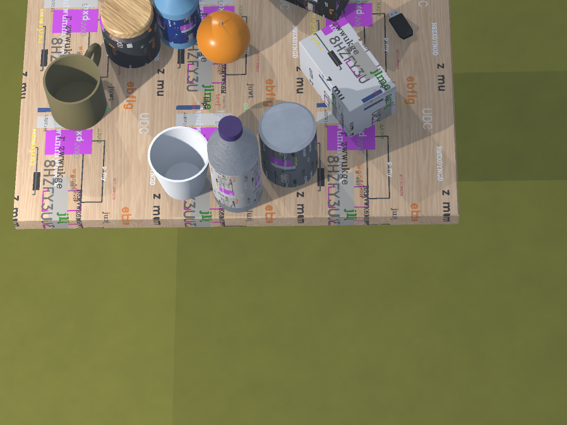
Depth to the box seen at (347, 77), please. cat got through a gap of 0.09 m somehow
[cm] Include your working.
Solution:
Physical size: about 14.4 cm
Edges: (316, 32), (379, 120)
Size in pixels = sqrt((379 - 316)^2 + (120 - 32)^2) = 108 px
Focal length: about 1940 px
Distance = focal length * physical size / size in pixels = 1940 * 14.4 / 108 = 258.7 cm
